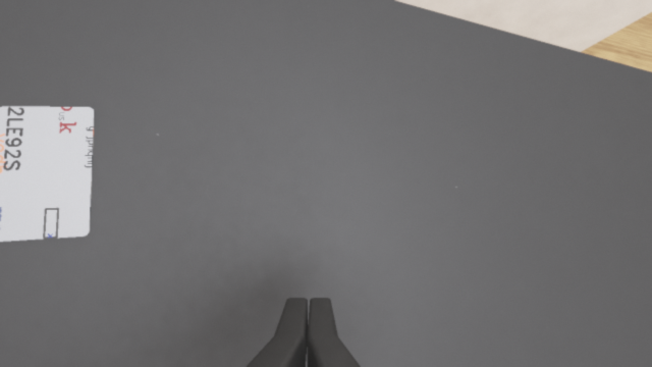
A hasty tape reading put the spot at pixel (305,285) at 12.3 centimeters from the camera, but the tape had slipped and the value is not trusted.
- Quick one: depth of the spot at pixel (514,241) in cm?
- Roughly 25.3 centimeters.
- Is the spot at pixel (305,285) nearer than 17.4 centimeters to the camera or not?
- No.
